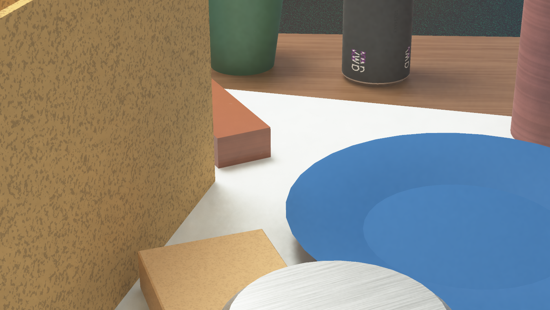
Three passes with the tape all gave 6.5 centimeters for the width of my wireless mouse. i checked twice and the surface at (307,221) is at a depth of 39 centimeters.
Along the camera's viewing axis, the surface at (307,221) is 39 centimeters out.
